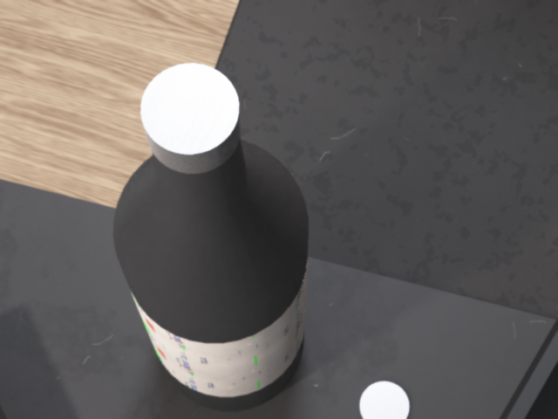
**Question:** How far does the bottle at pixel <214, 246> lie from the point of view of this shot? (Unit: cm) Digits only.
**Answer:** 47.4

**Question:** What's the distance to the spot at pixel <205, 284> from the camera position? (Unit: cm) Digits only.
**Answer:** 48.9

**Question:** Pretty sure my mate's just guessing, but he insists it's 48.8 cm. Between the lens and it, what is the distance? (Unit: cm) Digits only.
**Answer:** 48.9

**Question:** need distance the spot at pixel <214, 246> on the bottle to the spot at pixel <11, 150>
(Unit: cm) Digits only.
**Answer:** 115.3

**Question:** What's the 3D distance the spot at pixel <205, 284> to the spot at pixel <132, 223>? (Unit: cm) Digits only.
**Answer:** 3.6

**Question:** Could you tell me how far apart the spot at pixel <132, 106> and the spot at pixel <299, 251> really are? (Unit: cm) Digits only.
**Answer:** 111.7

